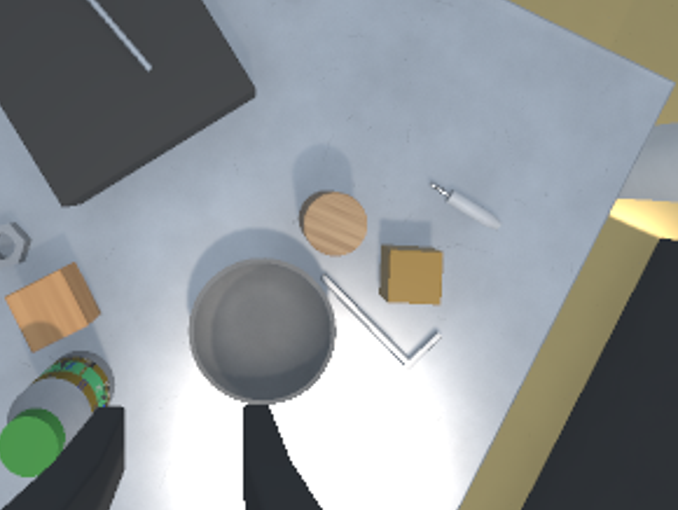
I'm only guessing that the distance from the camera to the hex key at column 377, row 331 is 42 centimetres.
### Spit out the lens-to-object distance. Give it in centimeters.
The camera is 46.2 centimetres from the hex key at column 377, row 331.

